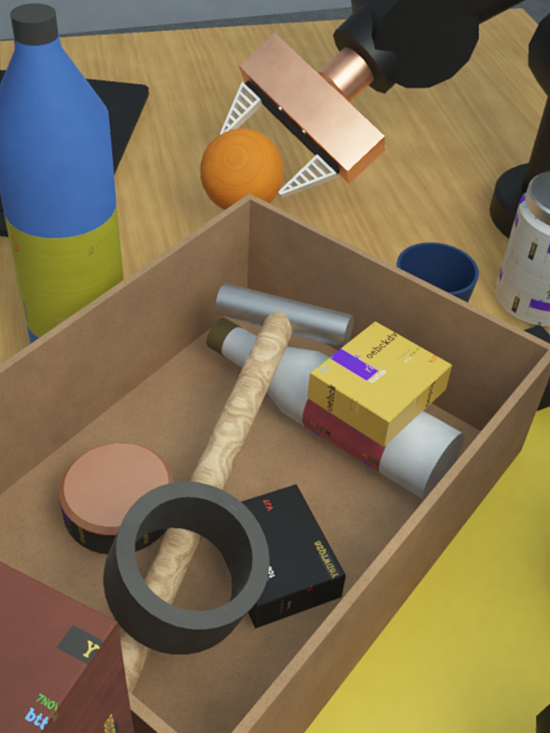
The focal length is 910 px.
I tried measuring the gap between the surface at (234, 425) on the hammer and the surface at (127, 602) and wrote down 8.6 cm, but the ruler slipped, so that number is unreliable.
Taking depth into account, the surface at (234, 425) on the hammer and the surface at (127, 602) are 16.8 cm apart.
